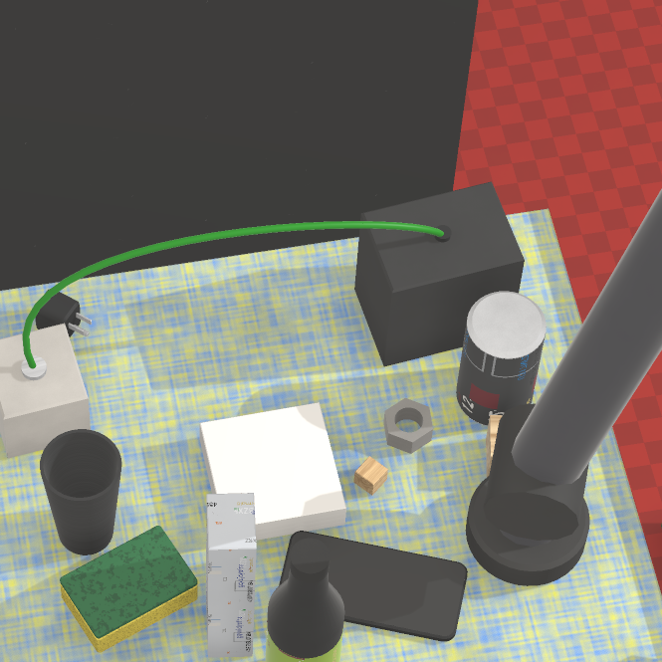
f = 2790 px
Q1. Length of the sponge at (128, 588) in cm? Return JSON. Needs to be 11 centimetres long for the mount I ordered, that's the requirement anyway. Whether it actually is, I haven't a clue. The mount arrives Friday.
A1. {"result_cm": 10}

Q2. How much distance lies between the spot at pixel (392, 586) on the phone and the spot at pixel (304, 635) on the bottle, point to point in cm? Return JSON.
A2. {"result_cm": 20}

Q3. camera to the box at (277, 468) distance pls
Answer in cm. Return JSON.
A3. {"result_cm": 236}

